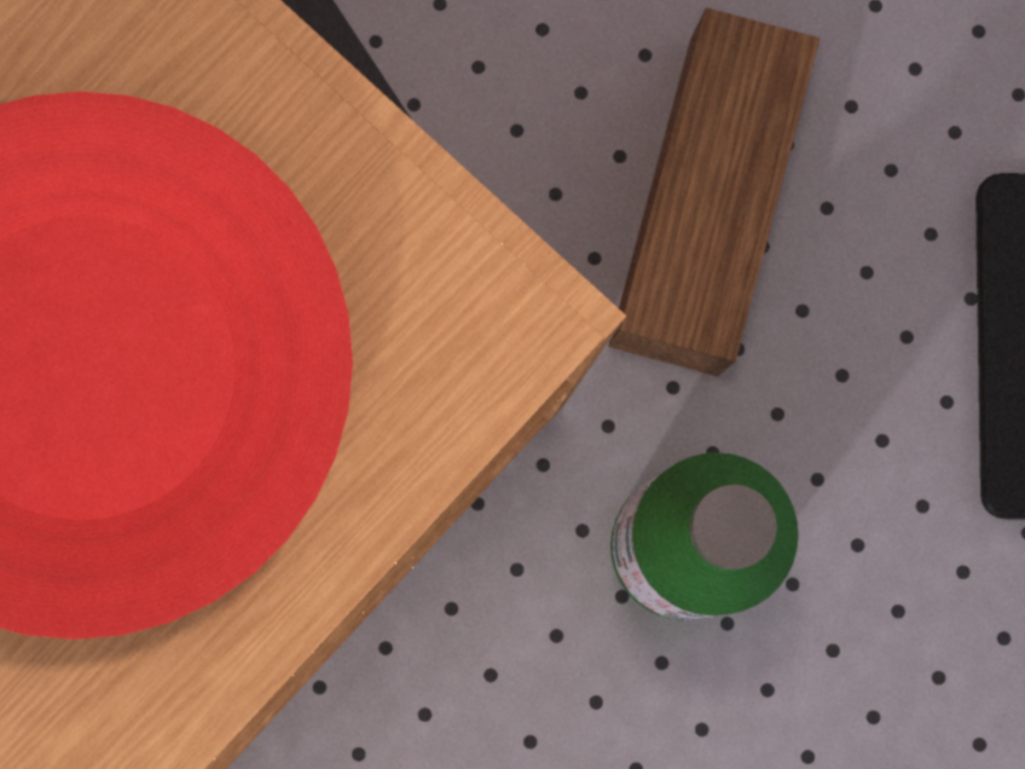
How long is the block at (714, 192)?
close to 14 cm
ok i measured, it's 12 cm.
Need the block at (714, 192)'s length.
It's 12 cm, as stated.
